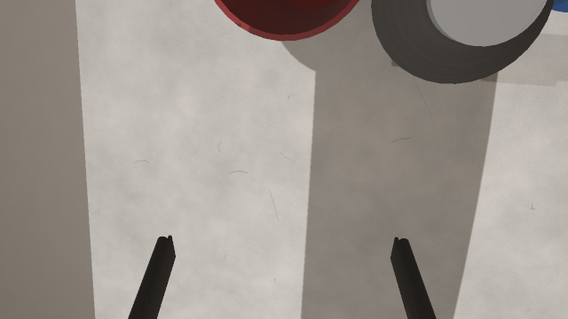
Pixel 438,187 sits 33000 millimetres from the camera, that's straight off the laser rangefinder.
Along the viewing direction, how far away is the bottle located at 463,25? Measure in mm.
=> 114 millimetres.
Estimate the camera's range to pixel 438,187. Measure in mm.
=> Roughly 292 millimetres. The 33000 millimetres figure must have the wrong number or unit.
